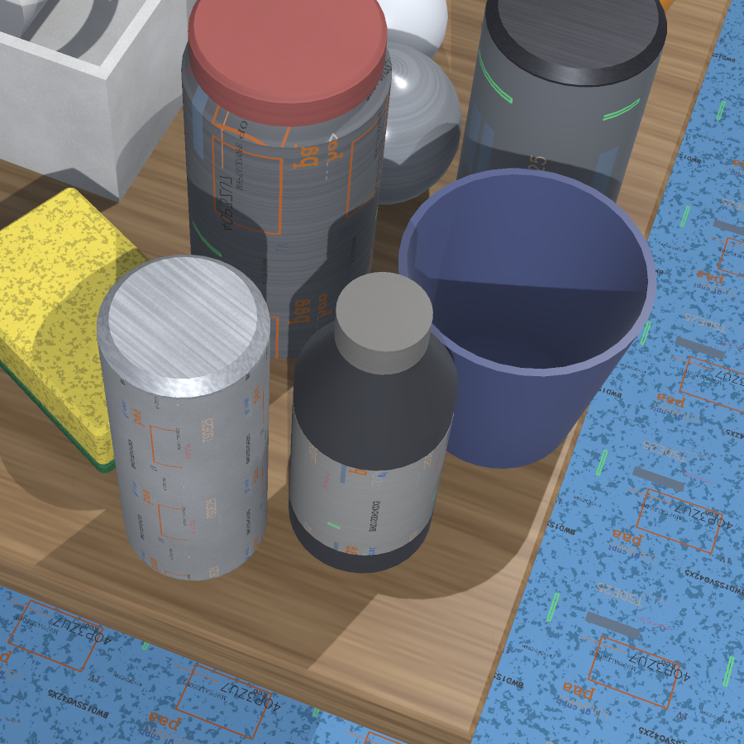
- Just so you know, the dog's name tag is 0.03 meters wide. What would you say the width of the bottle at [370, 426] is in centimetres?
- I'd estimate 5.2 centimeters.
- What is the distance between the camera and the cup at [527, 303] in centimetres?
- About 62.4 centimeters.
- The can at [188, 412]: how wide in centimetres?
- I'd put it at 5.1 centimeters.
